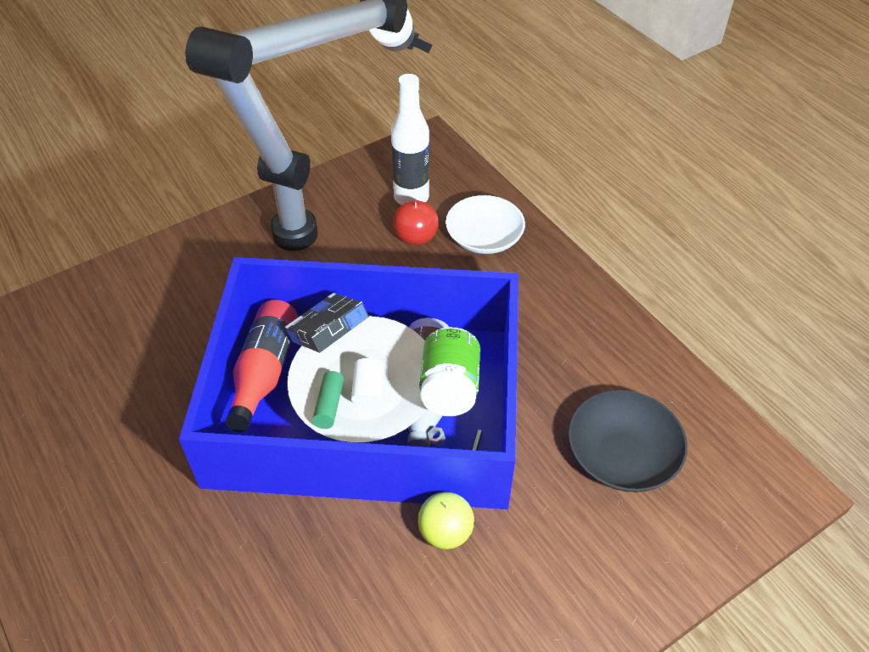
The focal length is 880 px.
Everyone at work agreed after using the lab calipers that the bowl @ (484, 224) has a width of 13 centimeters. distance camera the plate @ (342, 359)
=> 123 centimeters
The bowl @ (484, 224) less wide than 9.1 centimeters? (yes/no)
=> no
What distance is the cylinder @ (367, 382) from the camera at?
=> 115.6 centimeters
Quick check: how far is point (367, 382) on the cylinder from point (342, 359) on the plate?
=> 8.9 centimeters
